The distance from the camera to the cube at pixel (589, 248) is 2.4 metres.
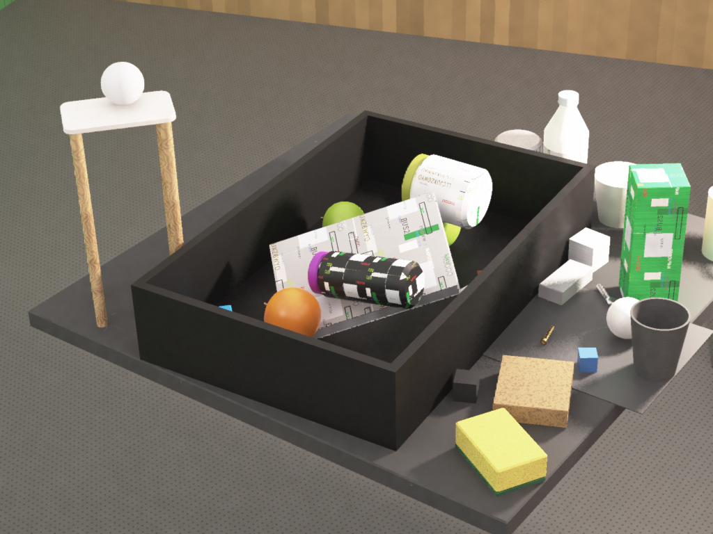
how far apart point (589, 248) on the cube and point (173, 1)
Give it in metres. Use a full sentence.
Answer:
Going straight from point (589, 248) on the cube to point (173, 1) covers 4.09 metres.
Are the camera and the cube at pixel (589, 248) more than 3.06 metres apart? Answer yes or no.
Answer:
No.
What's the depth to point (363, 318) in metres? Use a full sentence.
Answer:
Relative to the camera, point (363, 318) sits at a depth of 2.22 metres.
